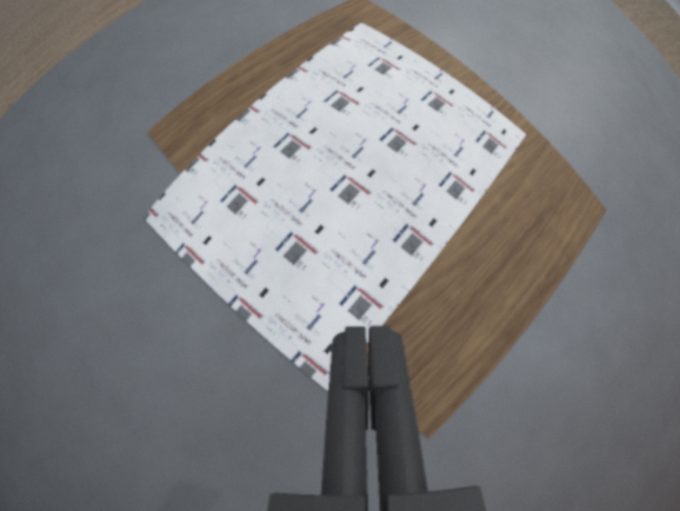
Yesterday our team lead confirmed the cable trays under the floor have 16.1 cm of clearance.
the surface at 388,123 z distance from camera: 28.1 cm
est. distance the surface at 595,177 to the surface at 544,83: 12.3 cm
